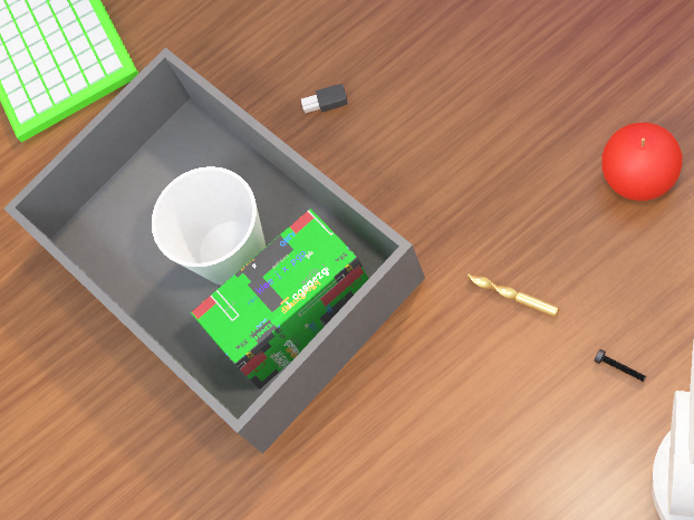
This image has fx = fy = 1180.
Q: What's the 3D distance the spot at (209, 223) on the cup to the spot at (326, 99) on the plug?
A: roughly 15.5 cm
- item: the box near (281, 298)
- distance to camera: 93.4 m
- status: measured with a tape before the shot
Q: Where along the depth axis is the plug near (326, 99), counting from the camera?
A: roughly 106.8 cm
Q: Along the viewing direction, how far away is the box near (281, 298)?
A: 93.4 m can't be right. It looks like about 93.4 cm.
